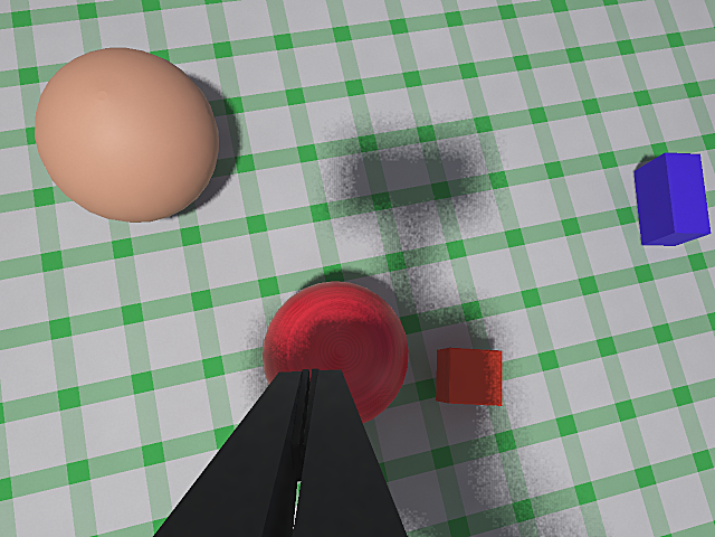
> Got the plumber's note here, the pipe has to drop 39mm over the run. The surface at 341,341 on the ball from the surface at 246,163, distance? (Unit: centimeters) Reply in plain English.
A straight line from the surface at 341,341 on the ball to the surface at 246,163 would be 11.1 cm long.
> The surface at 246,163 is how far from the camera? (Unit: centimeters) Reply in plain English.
Measured from the camera, the surface at 246,163 is 25.1 cm away.
